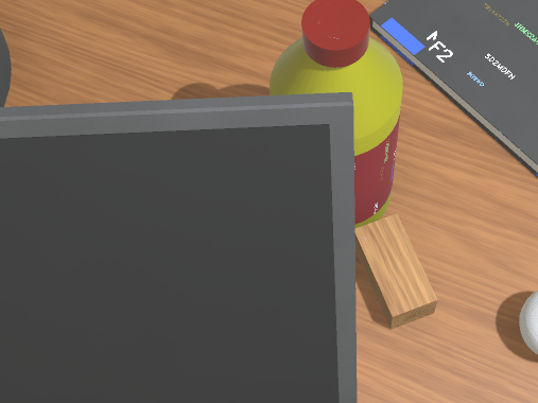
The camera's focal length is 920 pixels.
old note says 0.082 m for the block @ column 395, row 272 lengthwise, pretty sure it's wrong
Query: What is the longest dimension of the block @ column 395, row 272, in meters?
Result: 0.059
